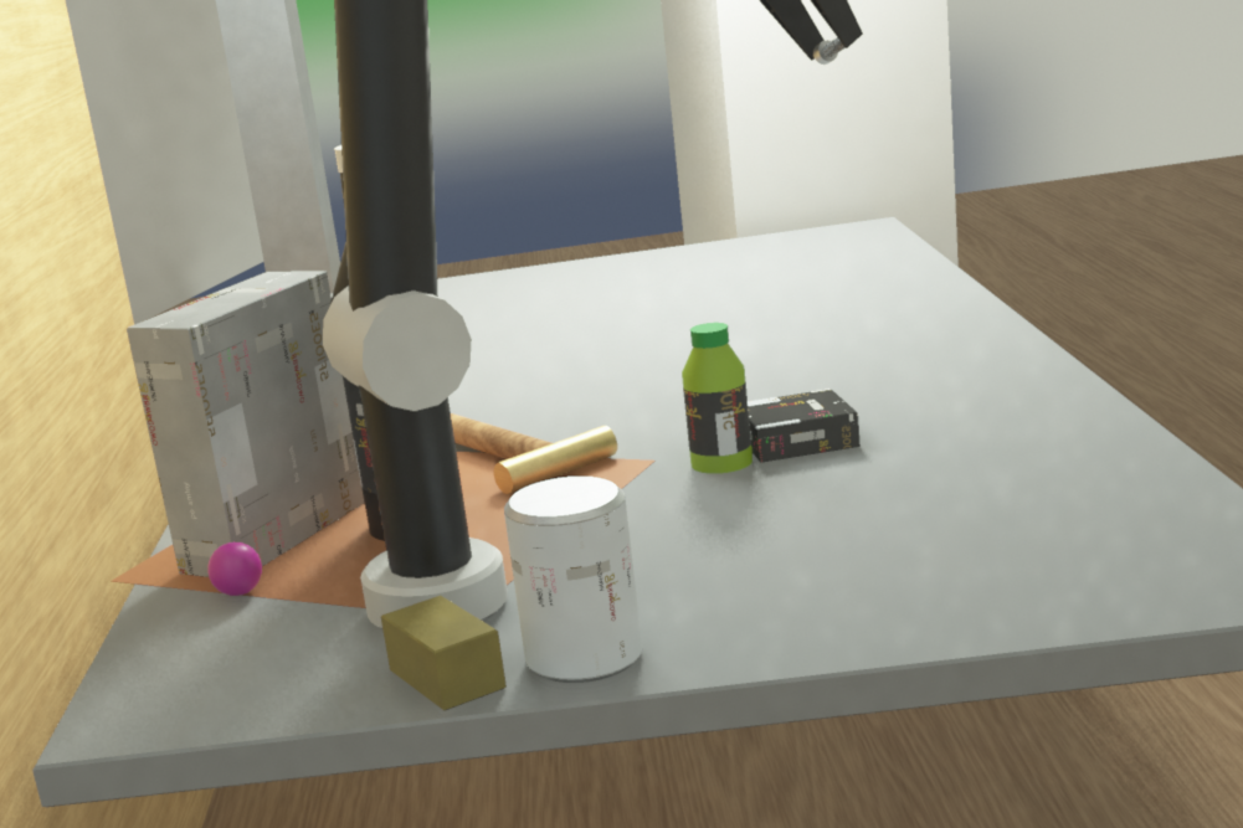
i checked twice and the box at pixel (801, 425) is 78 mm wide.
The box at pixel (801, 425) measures 78 mm across.
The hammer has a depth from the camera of 1202 mm.
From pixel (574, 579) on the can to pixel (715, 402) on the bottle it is 332 mm.
